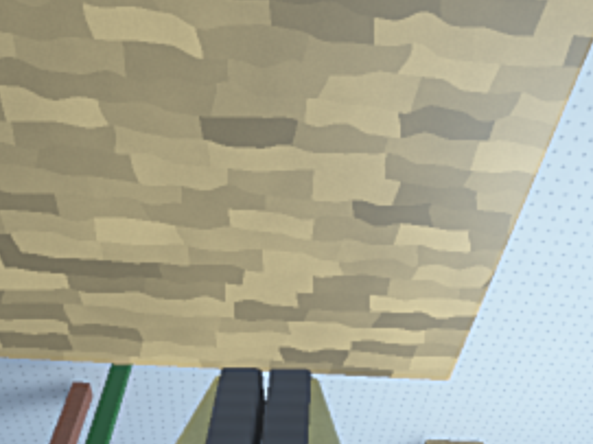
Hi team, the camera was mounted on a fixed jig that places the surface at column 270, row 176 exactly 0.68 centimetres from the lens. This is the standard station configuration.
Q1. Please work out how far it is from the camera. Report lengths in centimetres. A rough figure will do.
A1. That 0.68 centimetres doesn't fit this picture. I'd estimate 20 centimetres.

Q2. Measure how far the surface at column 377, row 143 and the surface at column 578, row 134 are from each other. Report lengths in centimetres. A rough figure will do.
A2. approximately 111 centimetres

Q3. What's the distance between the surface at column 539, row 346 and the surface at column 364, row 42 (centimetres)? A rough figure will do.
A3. approximately 156 centimetres

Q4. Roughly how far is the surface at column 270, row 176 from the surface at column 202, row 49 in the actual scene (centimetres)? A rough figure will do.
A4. approximately 5 centimetres

